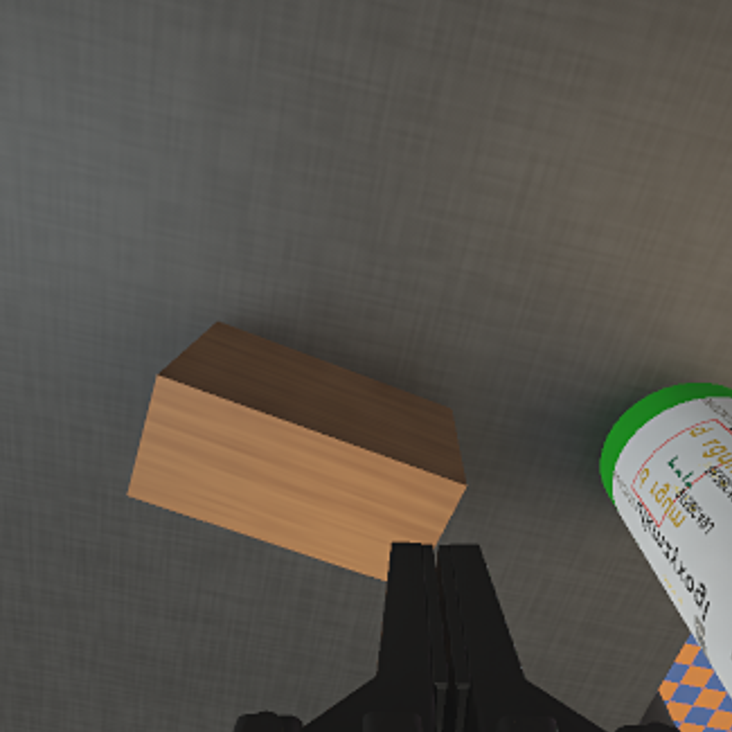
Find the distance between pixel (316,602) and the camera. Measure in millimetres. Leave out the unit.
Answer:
265
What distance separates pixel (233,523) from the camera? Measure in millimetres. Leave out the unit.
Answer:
182
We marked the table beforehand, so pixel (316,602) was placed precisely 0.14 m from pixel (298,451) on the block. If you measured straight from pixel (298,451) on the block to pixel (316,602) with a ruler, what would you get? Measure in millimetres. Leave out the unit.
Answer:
140
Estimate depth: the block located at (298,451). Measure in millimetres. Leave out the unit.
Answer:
187
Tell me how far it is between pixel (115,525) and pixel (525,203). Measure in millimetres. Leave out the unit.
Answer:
242
